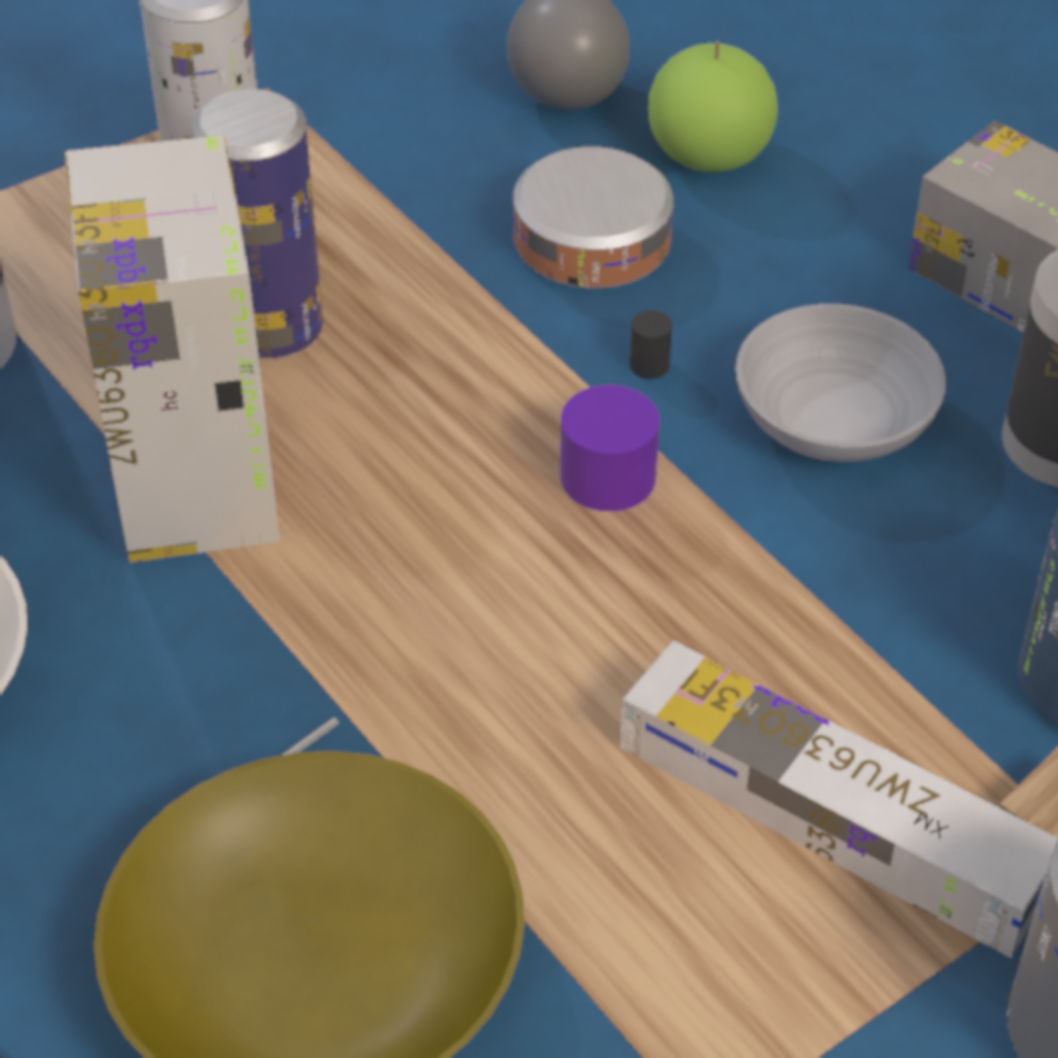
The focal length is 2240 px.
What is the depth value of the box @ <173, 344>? 0.952m
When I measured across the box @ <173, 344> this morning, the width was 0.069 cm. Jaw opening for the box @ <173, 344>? It looks closer to 0.069m, so I'd double-check that 0.069 cm.
